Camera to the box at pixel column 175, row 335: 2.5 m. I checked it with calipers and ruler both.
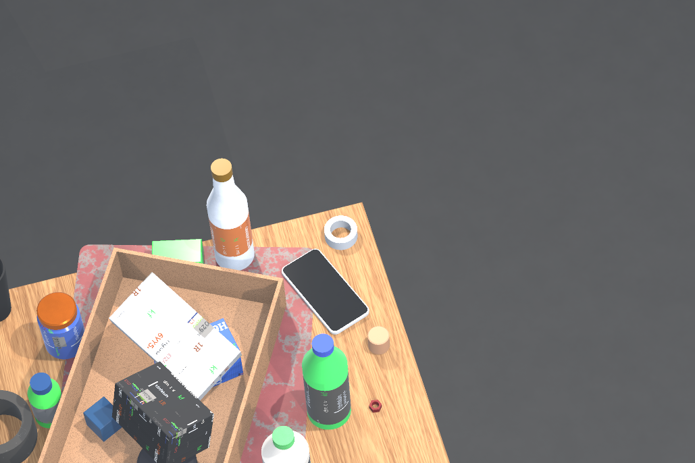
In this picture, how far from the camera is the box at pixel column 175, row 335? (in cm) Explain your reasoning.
Depth ≈ 250.0 cm (as stated)
Answer: 250.0 cm
